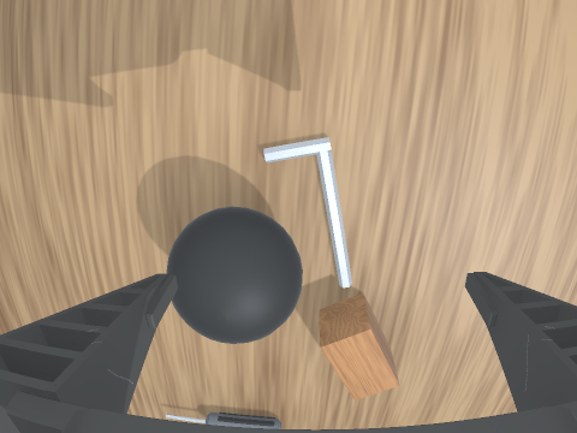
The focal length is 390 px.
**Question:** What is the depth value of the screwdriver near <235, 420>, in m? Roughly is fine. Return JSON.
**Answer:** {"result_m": 0.27}

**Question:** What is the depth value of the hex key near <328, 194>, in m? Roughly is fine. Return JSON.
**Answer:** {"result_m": 0.2}

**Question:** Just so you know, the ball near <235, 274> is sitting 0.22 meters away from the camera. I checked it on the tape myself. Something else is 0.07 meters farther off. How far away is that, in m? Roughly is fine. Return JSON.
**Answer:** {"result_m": 0.29}

